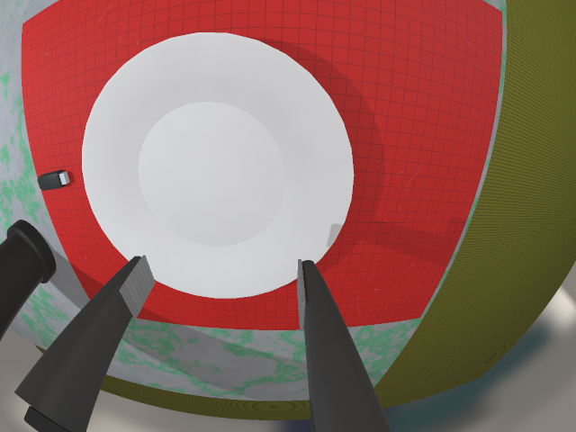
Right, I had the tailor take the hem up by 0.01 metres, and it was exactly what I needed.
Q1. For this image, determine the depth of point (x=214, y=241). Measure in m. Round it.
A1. 0.2

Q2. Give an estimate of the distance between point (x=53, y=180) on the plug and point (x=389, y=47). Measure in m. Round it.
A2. 0.3

